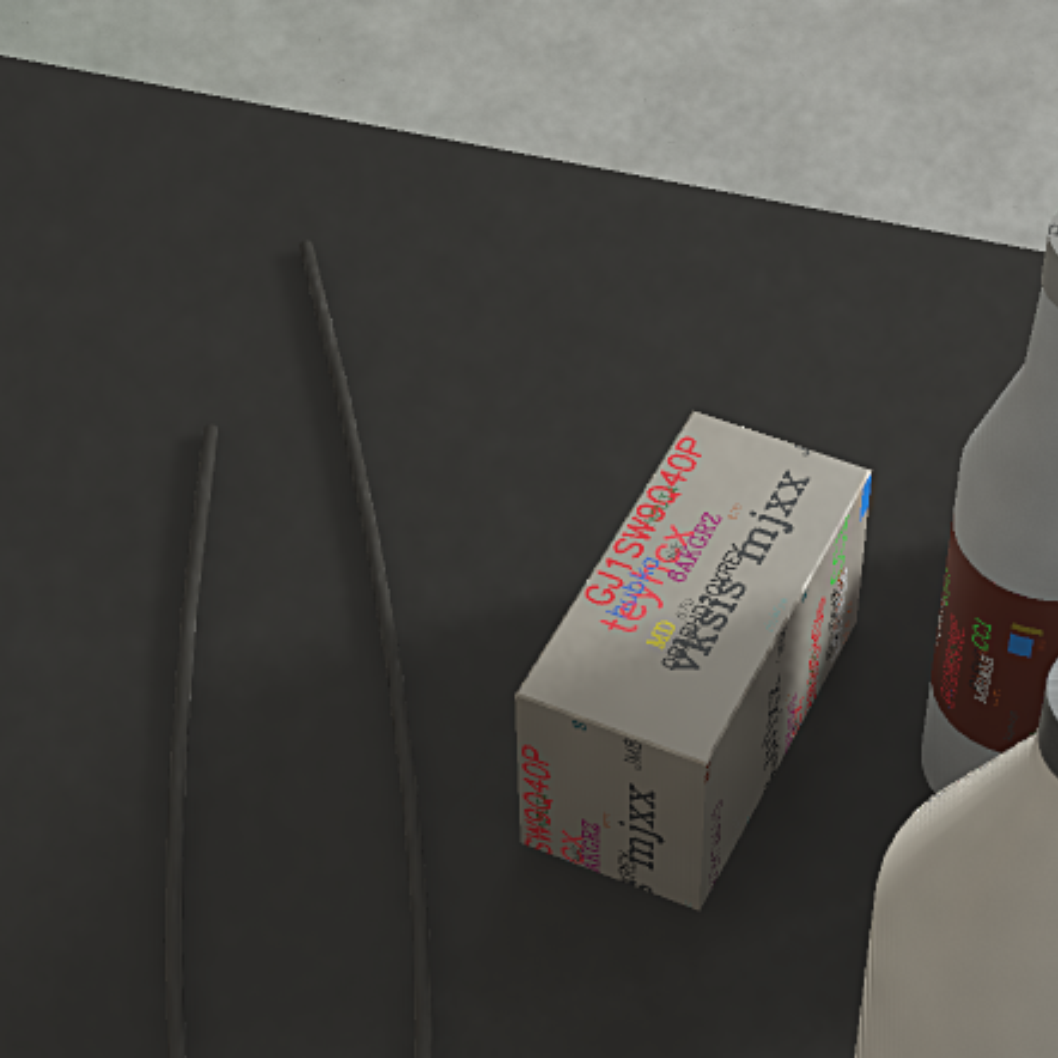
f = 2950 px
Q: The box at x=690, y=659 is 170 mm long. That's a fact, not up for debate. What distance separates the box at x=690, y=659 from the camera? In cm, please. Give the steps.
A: Real span = 17.0 cm, as given
Opposite edges: (575, 862), (800, 448)
Apparent span = √((800 − 575)² + (862 − 448)²) = 471 px
Depth = focal length × real span / apparent span = 2950 × 17.0 / 471 = 106.5 cm
